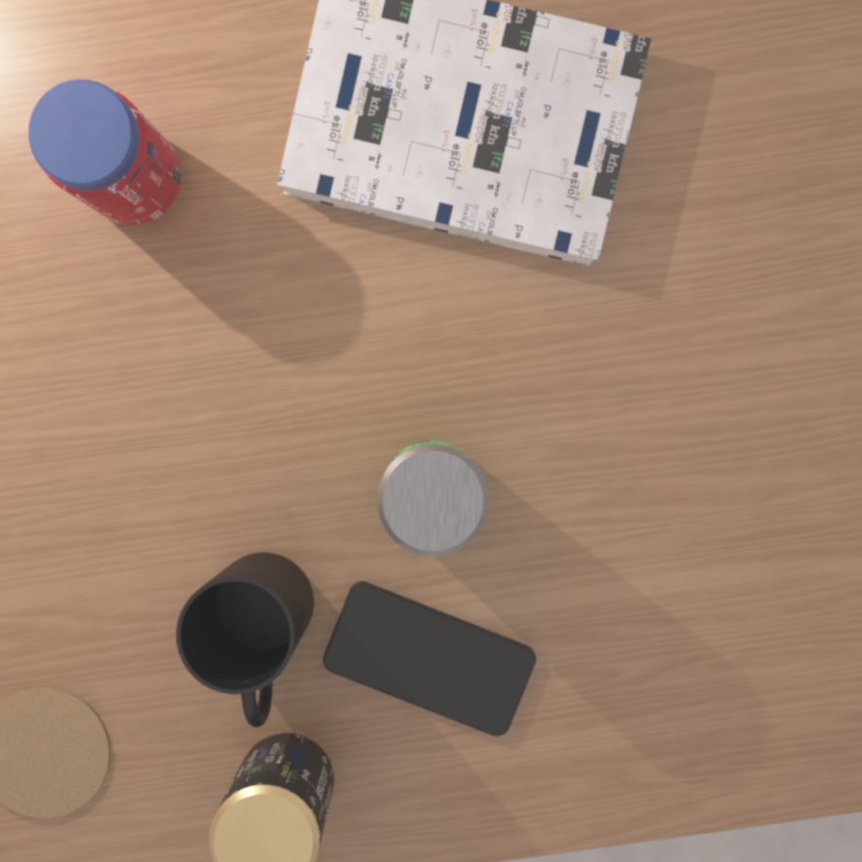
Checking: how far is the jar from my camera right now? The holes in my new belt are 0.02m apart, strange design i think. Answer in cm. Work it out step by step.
Physical size ≈ 7.2 cm
Endpoints: (66, 191), (142, 114)
Size in the image = √((142 - 66)² + (191 - 114)²) = 108 px
Focal length ≈ 910 px
Depth = focal length · physical size / size in the image = 910 · 7.2 / 108 = 60.7 cm
